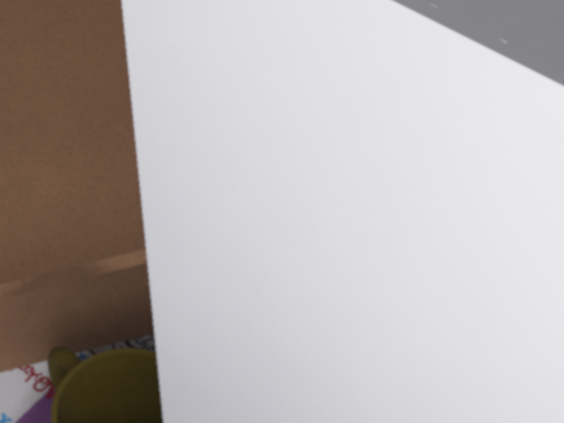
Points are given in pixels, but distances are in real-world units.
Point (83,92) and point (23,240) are 0.125 m apart.
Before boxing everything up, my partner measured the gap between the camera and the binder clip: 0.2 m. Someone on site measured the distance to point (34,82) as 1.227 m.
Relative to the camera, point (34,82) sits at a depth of 1.227 m.
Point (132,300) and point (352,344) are 0.552 m apart.
